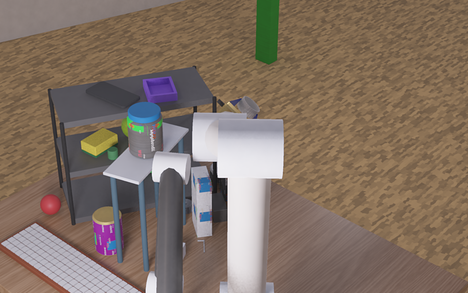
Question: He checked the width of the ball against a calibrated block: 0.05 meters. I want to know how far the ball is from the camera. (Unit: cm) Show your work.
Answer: Real size = 5.0 cm (your figure)
Edges: (40, 204), (60, 204)
Apparent size = 60 - 40 = 20 px
Focal length ~ 860 px
Depth = focal length * real size / apparent size = 860 * 5.0 / 20 = 215.0 cm
